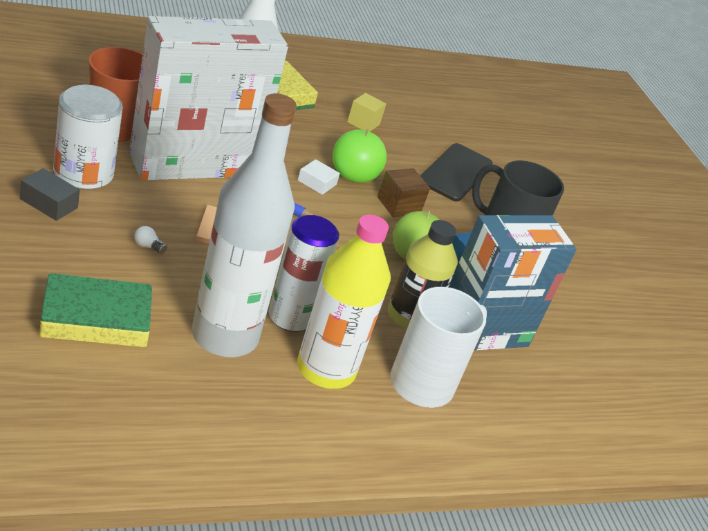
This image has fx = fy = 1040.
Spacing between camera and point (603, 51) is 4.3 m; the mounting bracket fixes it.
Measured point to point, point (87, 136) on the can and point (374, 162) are 0.383 m apart.
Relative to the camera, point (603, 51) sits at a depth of 4.3 m.
